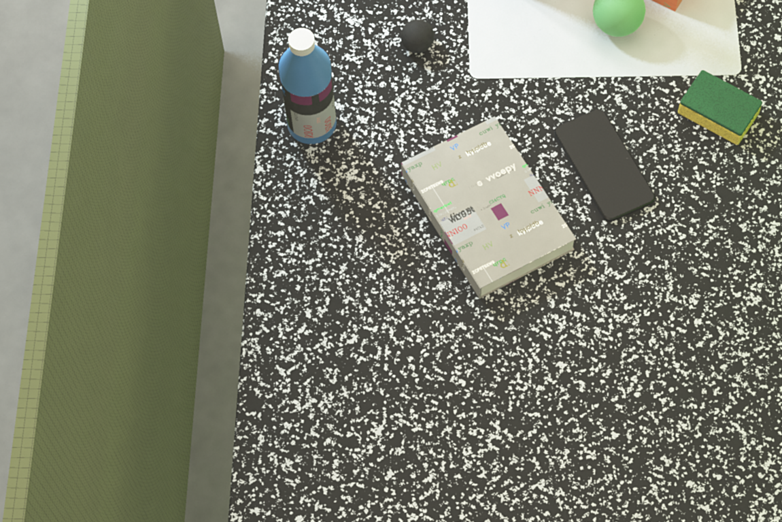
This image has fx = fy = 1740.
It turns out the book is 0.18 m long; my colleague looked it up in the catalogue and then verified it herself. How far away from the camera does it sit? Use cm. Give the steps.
Real size ≈ 18.0 cm, as given
Endpoints: (447, 140), (530, 272)
Size in pixels = sqrt((530 - 447)^2 + (272 - 140)^2) = 156 px
Depth = focal length * real size / size in pixels = 1740 * 18.0 / 156 = 200.8 cm
